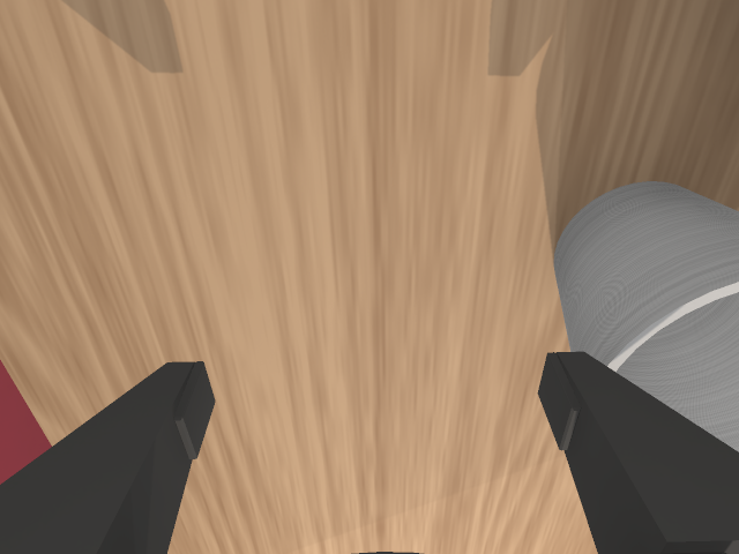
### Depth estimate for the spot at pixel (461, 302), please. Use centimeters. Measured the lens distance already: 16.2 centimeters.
16.2 centimeters

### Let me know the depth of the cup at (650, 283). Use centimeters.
~9.8 centimeters

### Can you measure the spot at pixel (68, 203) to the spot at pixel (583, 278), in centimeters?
~14.5 centimeters

